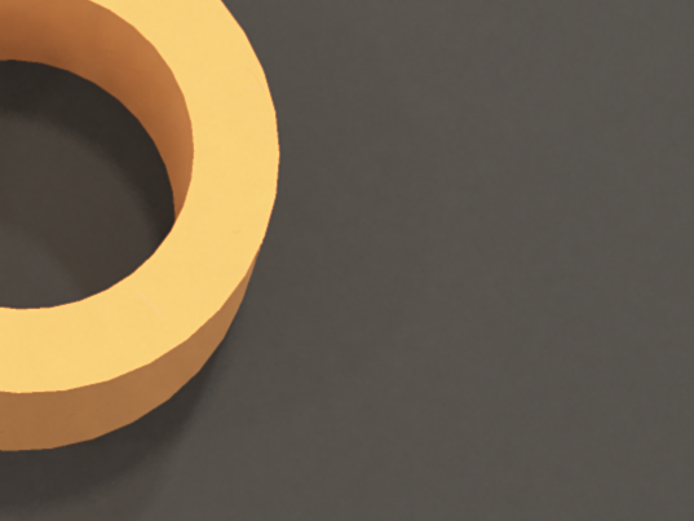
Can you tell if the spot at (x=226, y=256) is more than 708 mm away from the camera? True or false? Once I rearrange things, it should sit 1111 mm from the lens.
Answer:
false
